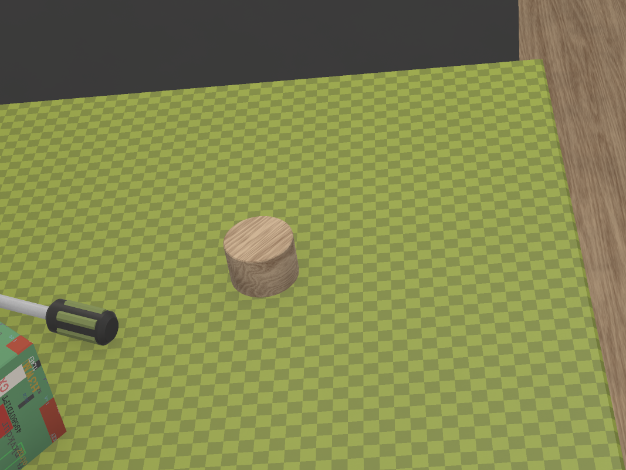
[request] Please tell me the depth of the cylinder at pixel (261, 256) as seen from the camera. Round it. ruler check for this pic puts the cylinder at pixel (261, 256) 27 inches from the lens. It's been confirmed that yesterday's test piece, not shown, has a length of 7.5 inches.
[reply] 27 inches
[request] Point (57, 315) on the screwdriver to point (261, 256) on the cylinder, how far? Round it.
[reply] 5 inches
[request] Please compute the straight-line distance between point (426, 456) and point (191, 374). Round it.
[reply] 5 inches
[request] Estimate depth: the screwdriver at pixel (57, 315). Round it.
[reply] 27 inches
